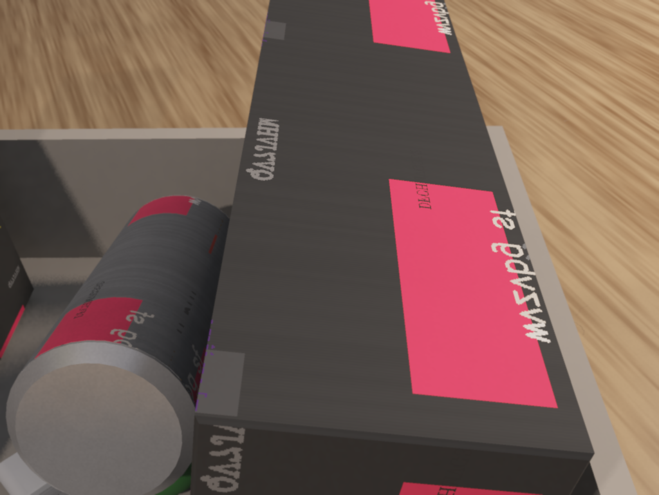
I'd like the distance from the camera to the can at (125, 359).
197 mm
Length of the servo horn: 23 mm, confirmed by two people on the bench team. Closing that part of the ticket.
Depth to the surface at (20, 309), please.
357 mm
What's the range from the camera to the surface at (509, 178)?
326 mm
